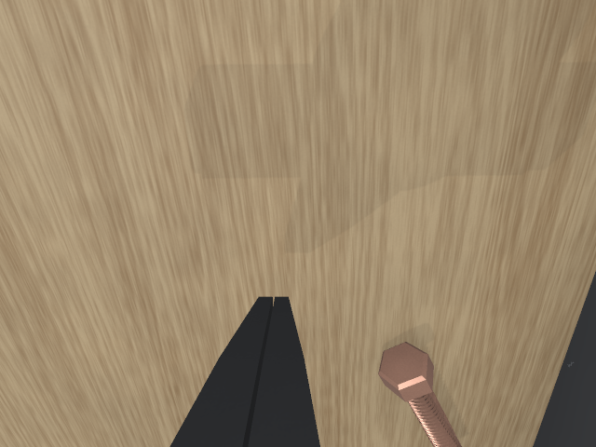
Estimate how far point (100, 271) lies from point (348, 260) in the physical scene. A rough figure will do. roughly 0.13 m
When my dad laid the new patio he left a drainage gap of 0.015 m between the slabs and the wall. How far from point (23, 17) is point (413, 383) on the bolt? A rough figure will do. roughly 0.23 m
